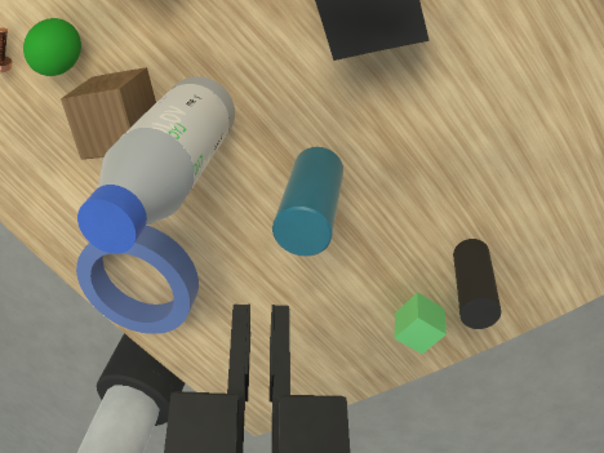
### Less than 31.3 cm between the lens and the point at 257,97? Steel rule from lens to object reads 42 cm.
no

